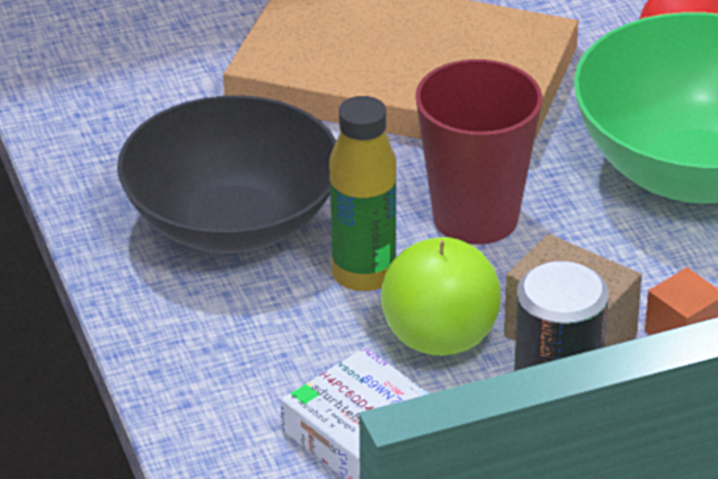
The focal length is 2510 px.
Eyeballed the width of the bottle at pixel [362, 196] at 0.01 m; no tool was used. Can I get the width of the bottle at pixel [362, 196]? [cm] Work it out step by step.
Distance from the camera ≈ 160.9 cm
Edges: (331, 193), (395, 193)
Span in pixels = 395 − 331 = 64 px
Physical span = distance from the camera × span in pixels ÷ focal length = 160.9 × 64 ÷ 2510 = 4.1 cm
